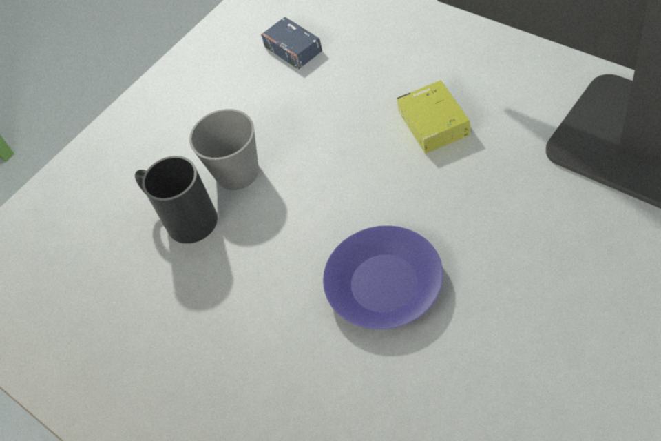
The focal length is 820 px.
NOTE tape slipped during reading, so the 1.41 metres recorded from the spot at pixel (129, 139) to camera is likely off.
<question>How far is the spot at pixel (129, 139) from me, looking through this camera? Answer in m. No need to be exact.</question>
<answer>1.19</answer>
